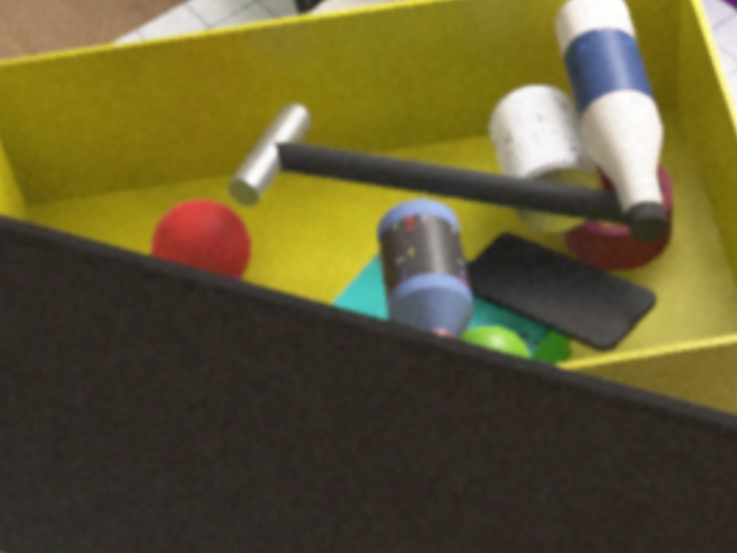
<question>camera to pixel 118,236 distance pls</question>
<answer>1.56 m</answer>
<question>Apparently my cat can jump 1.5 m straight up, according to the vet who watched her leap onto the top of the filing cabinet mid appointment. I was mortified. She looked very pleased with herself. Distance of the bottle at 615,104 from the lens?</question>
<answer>1.35 m</answer>
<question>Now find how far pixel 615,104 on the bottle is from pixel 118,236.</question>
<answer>0.47 m</answer>
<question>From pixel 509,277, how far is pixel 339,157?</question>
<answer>0.17 m</answer>
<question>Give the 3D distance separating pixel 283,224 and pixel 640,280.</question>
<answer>0.32 m</answer>
